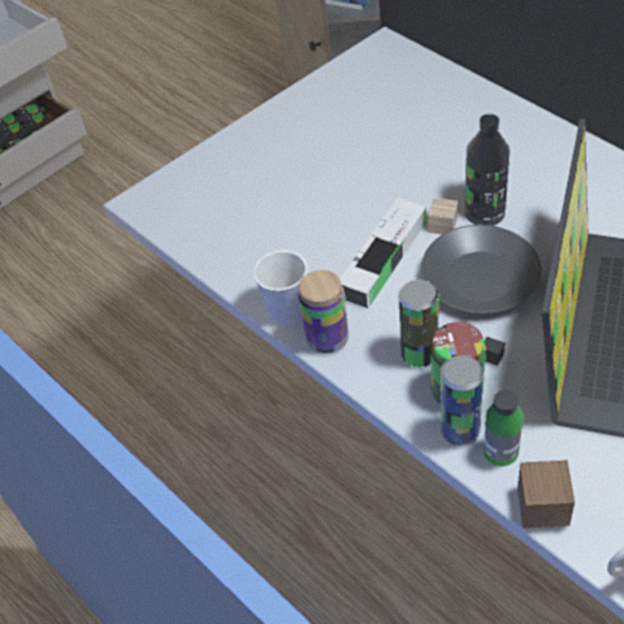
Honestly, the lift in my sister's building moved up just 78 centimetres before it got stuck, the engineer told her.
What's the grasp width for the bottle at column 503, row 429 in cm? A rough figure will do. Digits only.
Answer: 4
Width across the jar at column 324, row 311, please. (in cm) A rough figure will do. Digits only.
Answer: 6
